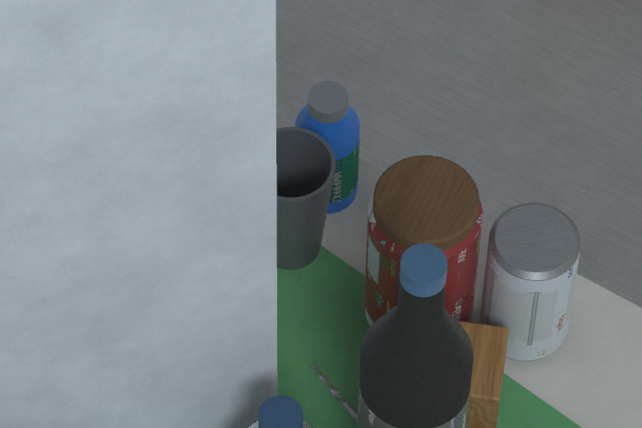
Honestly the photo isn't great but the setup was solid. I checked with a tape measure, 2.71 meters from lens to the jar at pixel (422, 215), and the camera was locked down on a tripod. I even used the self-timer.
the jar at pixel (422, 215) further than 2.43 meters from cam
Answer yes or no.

Yes

